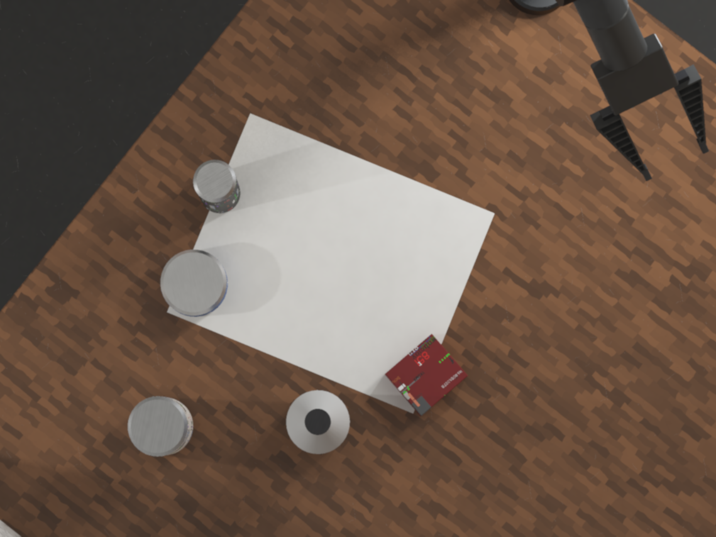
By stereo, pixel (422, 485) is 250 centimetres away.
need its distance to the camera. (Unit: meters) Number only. 2.5
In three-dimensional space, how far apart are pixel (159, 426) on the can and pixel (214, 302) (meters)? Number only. 0.18
